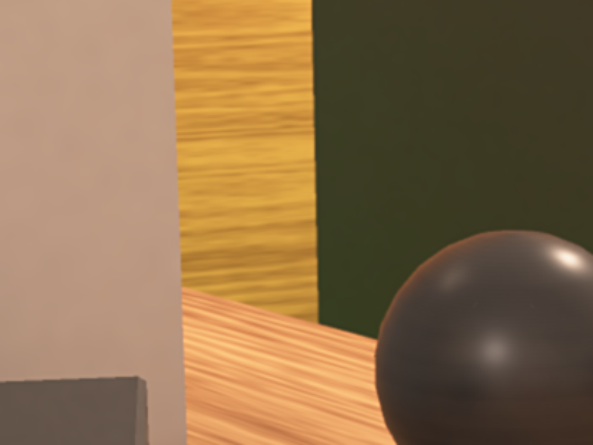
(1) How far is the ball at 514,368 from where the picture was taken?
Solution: 0.358 m
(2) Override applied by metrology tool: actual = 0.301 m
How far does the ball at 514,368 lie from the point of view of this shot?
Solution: 0.301 m
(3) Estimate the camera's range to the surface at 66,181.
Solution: 0.299 m
